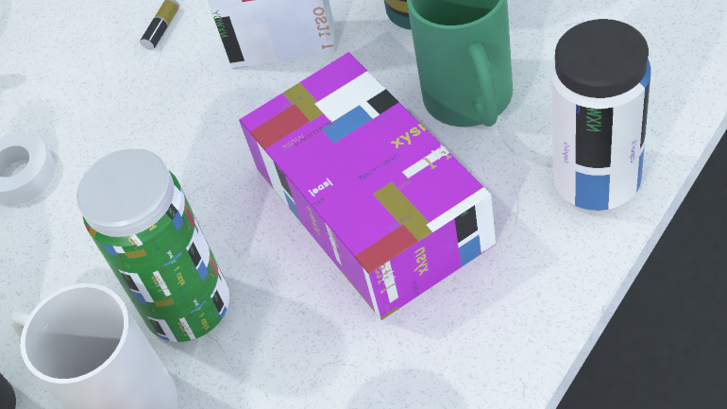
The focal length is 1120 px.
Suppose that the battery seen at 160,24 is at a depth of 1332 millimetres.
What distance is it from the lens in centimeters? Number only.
133.2
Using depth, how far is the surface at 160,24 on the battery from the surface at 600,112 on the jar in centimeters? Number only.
58.1
